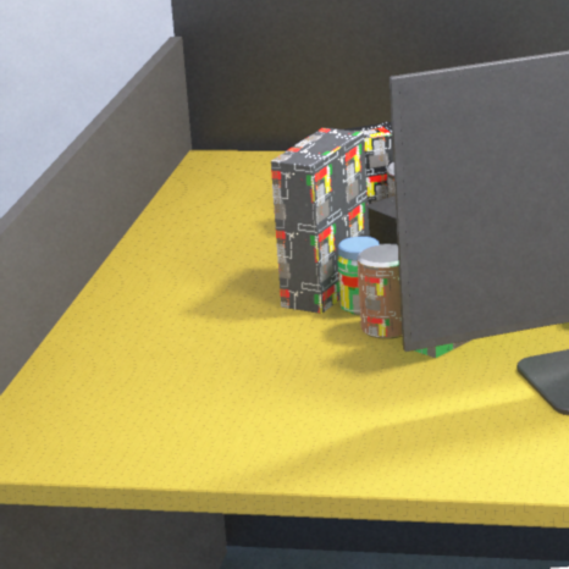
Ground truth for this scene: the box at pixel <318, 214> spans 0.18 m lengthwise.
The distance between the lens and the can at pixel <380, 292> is 2.07 m.
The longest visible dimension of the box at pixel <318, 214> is 0.18 m.
